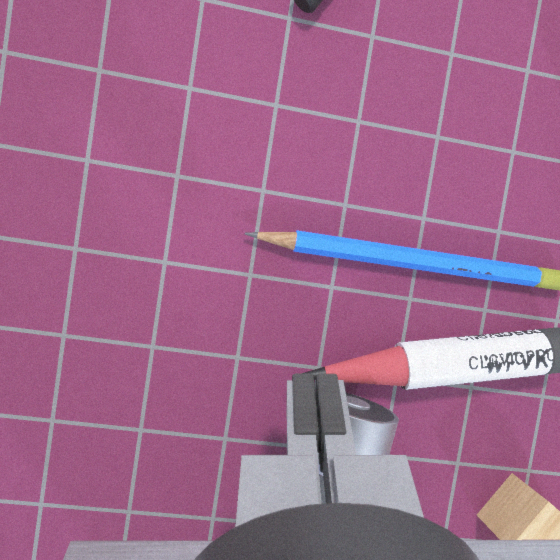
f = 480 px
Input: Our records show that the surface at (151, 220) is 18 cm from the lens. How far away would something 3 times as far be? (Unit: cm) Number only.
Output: 54
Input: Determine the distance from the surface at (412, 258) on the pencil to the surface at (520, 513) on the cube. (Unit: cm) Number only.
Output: 10.8
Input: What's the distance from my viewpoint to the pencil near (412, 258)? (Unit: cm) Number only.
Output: 18.5
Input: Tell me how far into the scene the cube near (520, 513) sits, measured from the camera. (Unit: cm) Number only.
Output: 18.8
